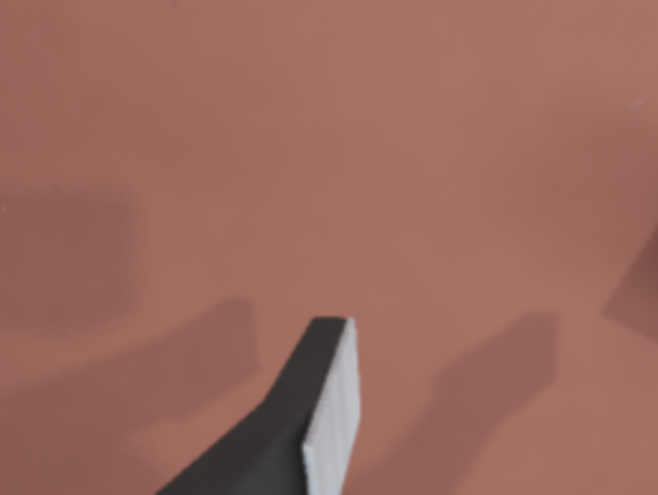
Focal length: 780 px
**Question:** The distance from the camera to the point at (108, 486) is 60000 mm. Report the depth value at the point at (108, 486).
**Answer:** It looks closer to 232 mm, so I'd double-check that 60000 mm.

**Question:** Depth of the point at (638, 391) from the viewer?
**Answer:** About 184 mm.

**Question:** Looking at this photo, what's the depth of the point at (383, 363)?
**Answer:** About 194 mm.

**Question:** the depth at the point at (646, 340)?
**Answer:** About 178 mm.

